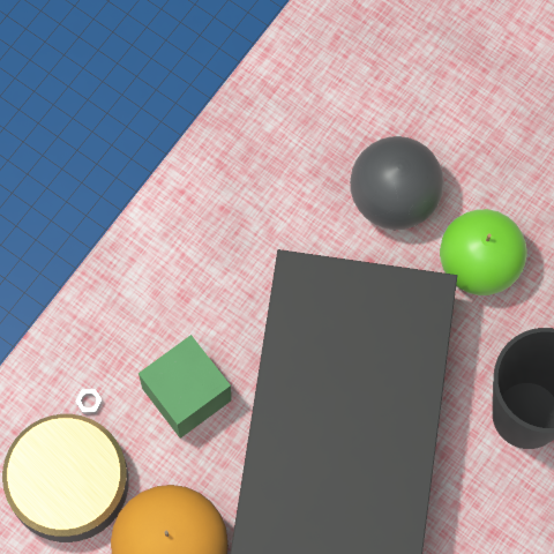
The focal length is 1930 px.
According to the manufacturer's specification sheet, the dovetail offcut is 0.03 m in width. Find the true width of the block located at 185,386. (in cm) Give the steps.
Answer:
Depth: about 132.5 cm
Edges: (157, 407), (213, 365)
Span in the image = sqrt((213 - 157)^2 + (407 - 365)^2) = 70 px
True span = depth * span in the image / focal length = 132.5 * 70 / 1930 = 4.8 cm
